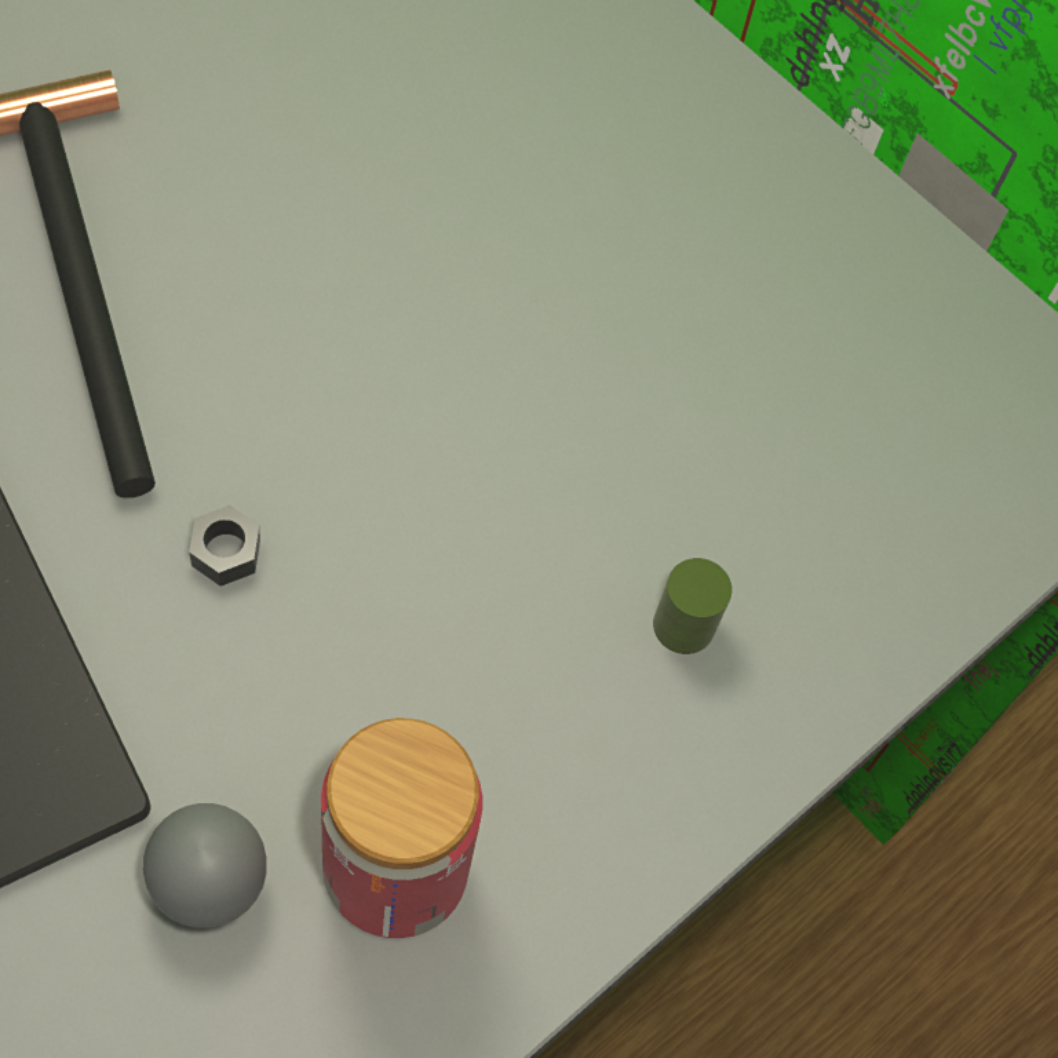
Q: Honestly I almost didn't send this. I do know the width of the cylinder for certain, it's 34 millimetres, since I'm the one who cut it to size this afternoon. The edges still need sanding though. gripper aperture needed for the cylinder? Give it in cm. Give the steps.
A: Real span ~ 3.4 cm (from the question)
Answer: 3.4 cm
